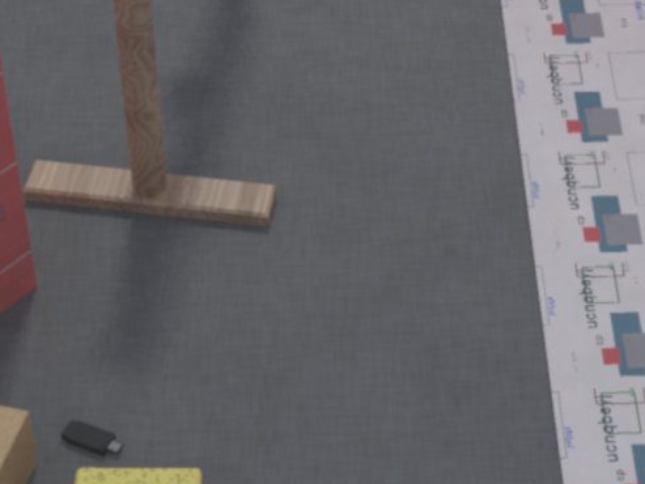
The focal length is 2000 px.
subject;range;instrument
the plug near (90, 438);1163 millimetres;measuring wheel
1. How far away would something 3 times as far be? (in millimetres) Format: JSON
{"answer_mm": 3489}
